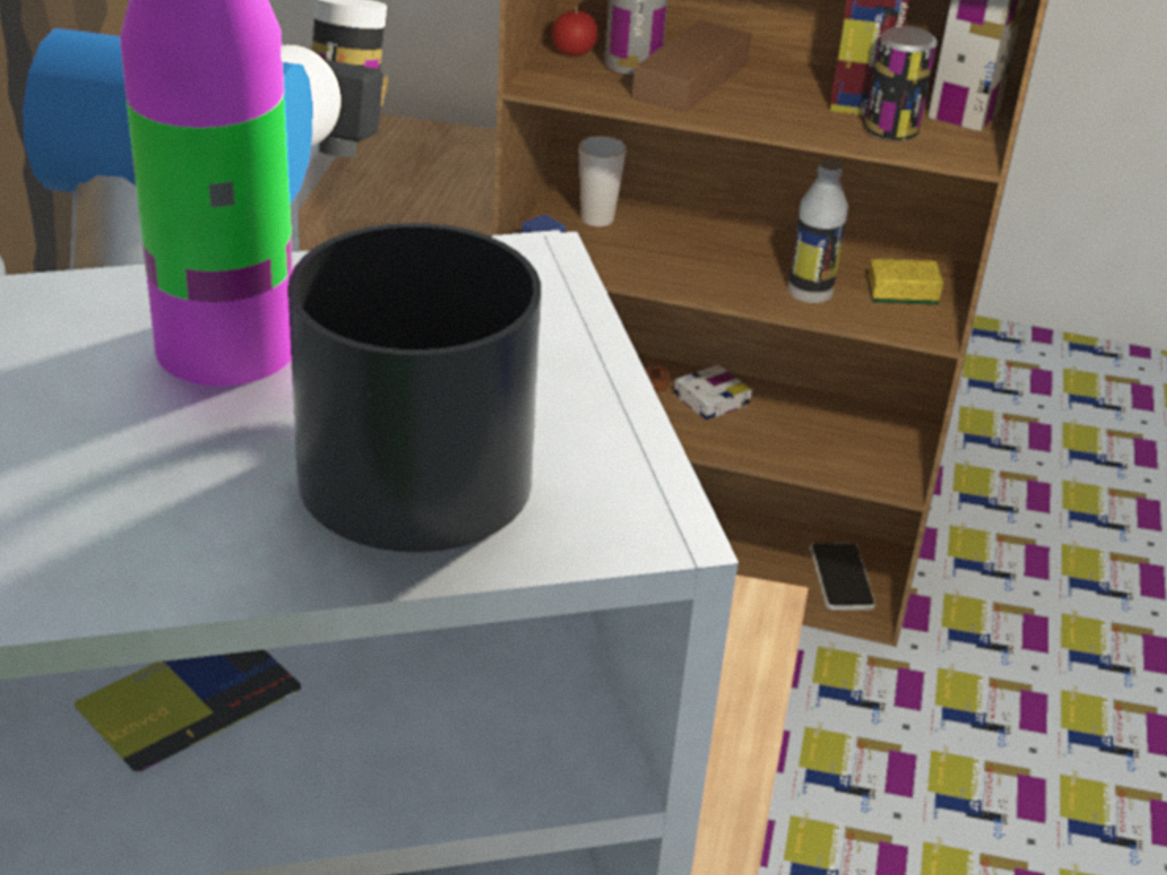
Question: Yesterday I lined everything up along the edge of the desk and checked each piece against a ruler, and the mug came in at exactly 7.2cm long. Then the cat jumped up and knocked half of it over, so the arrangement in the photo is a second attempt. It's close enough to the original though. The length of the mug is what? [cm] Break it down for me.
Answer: True span ~ 7.2 cm (as stated)
Answer: 7.2 cm
